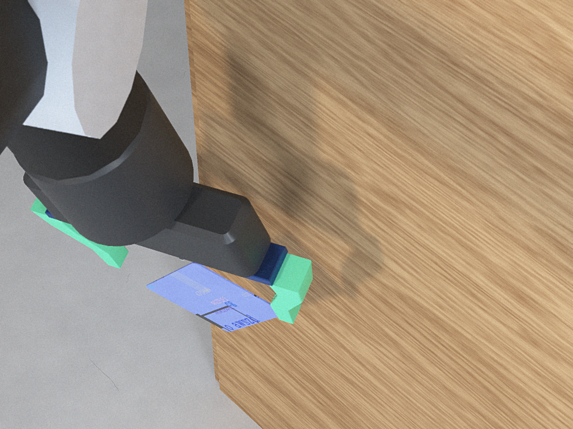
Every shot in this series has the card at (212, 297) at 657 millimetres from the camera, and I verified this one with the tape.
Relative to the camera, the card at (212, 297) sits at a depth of 657 millimetres.
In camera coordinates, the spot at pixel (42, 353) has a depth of 918 millimetres.
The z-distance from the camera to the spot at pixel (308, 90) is 583 millimetres.
